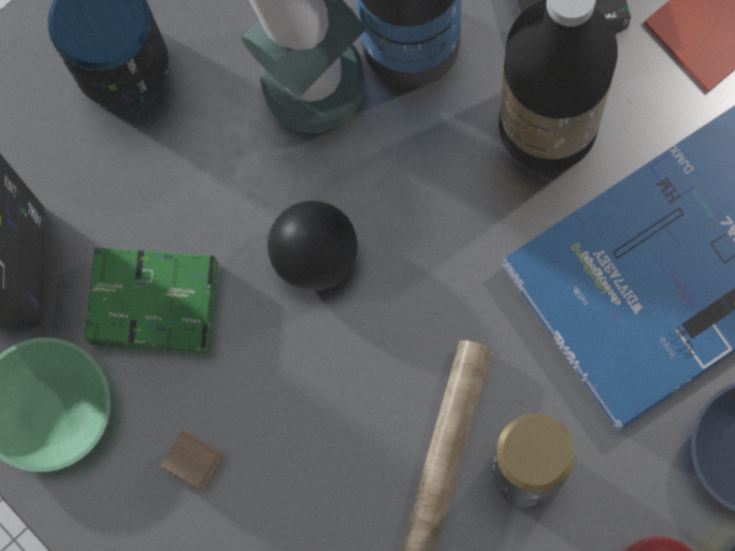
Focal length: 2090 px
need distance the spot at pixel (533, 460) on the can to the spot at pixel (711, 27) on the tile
About 0.4 m.

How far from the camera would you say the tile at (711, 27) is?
About 1.59 m.

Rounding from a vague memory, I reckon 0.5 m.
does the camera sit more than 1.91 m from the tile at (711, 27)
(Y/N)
N.

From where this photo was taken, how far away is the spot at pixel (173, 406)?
About 1.56 m.

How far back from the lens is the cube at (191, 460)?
About 1.52 m.

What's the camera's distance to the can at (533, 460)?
About 1.4 m.

